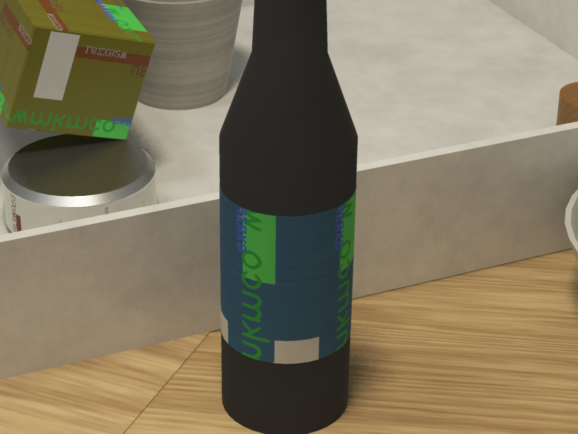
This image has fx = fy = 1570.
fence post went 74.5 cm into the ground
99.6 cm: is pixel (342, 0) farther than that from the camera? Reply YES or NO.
YES.
